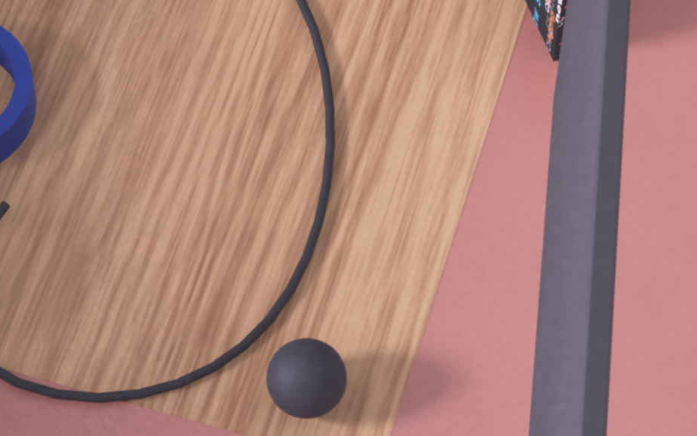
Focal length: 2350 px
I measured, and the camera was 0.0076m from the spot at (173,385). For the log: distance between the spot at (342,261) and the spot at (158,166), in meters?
0.12m
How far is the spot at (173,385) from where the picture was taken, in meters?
Roughly 1.21m. The 0.0076m figure must have the wrong number or unit.
